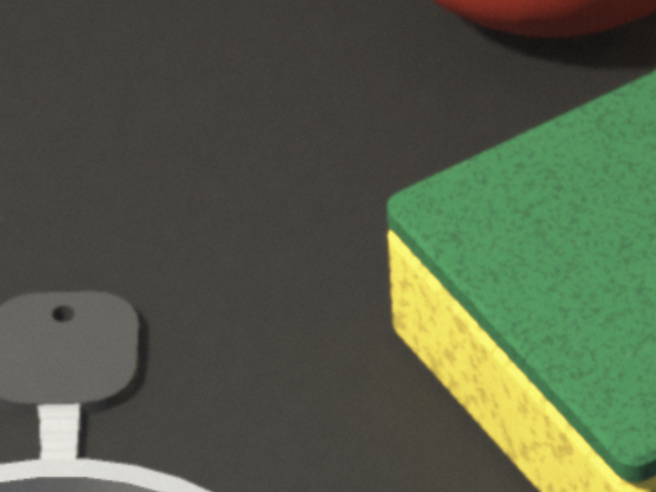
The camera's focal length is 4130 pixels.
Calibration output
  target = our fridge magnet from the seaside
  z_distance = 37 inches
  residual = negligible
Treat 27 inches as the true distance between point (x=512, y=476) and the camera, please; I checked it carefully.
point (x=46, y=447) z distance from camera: 27.2 inches.
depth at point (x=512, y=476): 27 inches.
